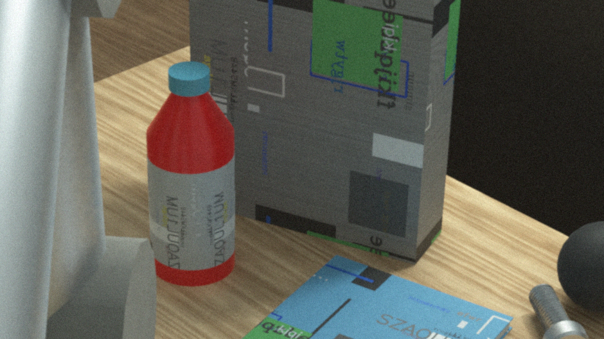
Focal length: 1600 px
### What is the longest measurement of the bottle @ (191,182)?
Estimated 17.2 centimetres.

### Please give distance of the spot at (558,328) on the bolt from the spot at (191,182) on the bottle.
Just about 28.1 centimetres.

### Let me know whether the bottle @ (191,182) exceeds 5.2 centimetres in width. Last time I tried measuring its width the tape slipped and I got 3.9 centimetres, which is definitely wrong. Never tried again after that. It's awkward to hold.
Yes

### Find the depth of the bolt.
It's 111.5 centimetres away.

